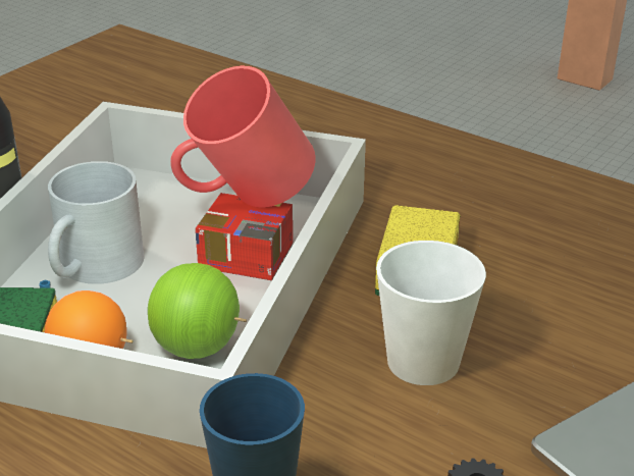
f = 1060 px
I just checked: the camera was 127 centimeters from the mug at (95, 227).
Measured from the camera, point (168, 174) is 154 centimeters away.
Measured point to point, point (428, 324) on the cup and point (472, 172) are 51 centimeters apart.
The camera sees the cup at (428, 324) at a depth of 110 centimeters.
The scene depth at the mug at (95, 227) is 127 centimeters.
